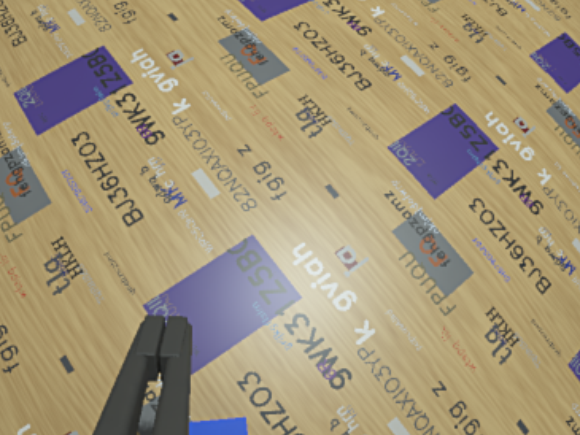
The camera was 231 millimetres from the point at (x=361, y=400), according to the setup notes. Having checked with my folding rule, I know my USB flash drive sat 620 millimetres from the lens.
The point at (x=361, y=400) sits 231 millimetres from the camera.
